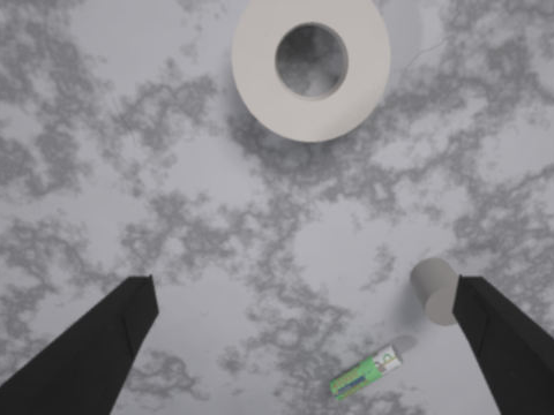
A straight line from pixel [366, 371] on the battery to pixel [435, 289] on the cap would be 8.1 cm long.
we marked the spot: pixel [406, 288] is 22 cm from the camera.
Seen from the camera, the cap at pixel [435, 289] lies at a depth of 18.7 cm.
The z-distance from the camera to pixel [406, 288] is 22 cm.
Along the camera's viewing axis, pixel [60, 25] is 17.5 cm out.
